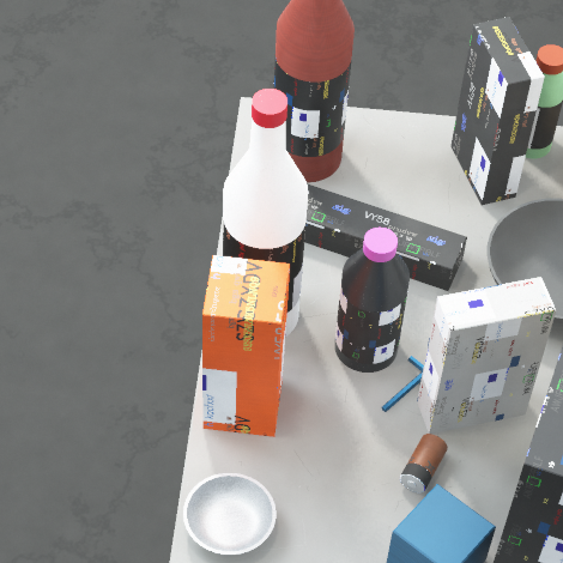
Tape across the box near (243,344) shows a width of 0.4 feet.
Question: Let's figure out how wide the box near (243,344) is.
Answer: 0.4 feet

